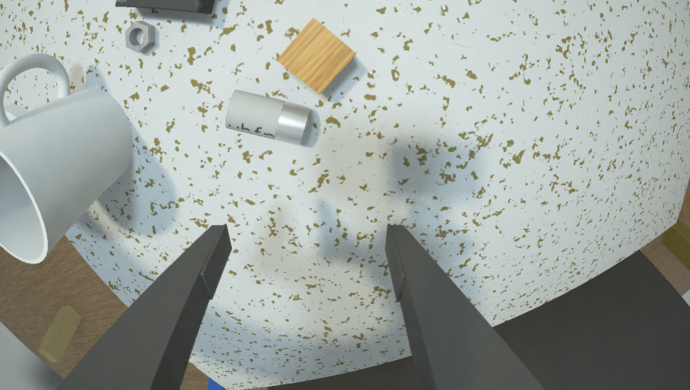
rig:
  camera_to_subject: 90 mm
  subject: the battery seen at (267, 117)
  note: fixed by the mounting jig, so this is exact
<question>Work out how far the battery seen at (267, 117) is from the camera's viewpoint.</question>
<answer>90 mm</answer>
